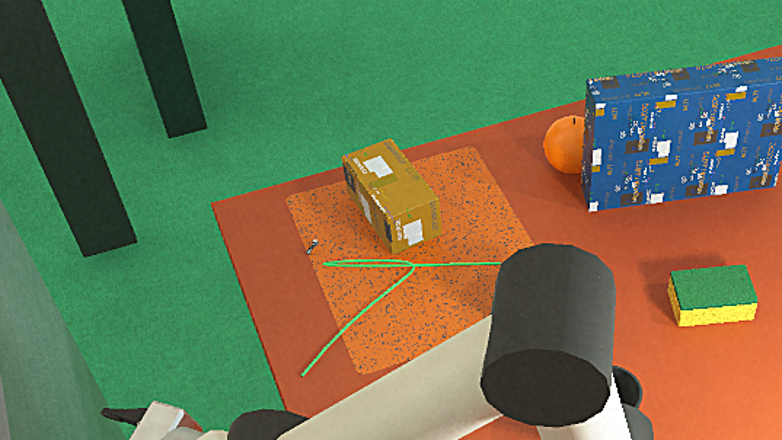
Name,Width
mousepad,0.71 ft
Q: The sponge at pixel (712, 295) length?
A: ~0.3 ft
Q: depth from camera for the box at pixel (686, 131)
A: ~4.5 ft
